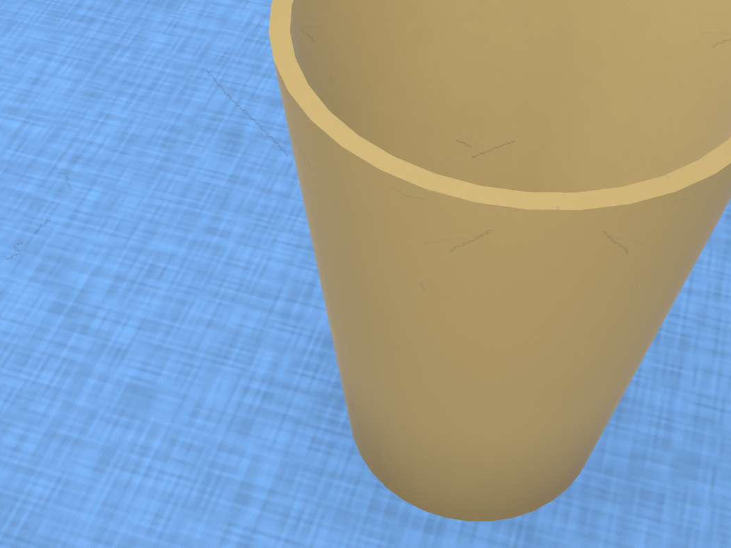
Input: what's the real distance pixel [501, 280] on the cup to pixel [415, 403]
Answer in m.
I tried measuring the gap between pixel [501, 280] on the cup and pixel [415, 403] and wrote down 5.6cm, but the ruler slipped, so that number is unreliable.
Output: approx. 0.044 m
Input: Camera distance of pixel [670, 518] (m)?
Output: approx. 0.227 m
